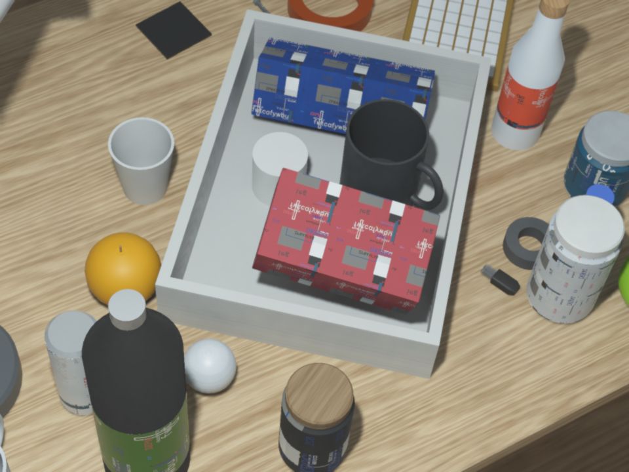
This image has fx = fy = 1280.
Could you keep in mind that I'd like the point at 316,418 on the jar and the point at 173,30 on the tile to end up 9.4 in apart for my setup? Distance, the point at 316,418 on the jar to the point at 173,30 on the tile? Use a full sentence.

The direct distance between the point at 316,418 on the jar and the point at 173,30 on the tile works out to 24.6 in.

